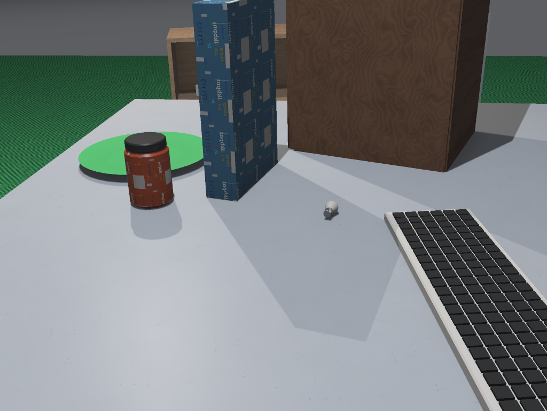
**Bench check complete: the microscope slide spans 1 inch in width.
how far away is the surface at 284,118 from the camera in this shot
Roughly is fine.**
56 inches

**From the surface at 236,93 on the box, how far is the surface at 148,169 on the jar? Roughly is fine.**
7 inches

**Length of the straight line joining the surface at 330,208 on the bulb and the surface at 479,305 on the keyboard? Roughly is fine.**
12 inches

